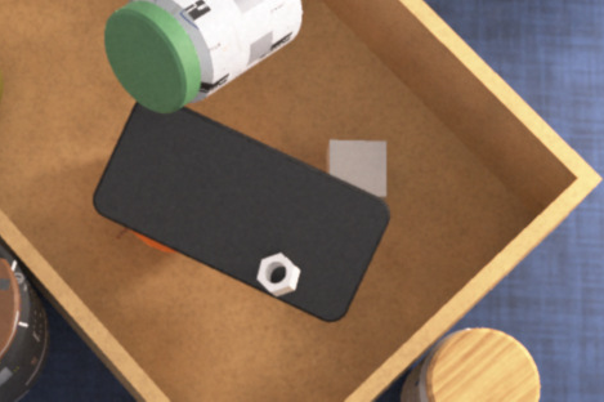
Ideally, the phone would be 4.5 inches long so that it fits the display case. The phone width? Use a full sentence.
Width-wise, the phone comes in at 3 inches.
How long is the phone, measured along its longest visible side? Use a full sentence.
The overall length of the phone works out to 6.1 inches.
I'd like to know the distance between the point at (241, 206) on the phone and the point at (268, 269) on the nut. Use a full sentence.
The straight-line distance between the point at (241, 206) on the phone and the point at (268, 269) on the nut is 1.5 inches.
